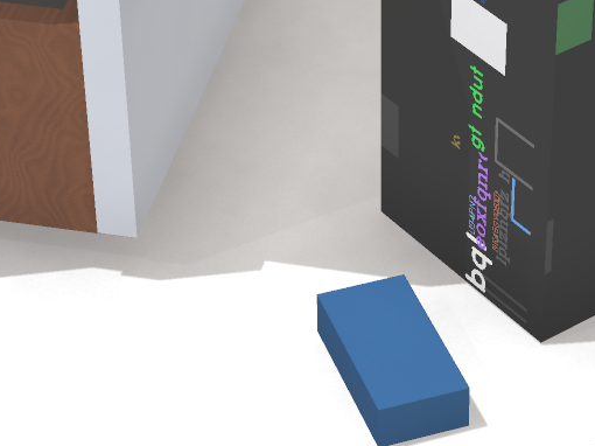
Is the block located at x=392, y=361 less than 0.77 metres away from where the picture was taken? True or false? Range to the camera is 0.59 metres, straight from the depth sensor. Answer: true
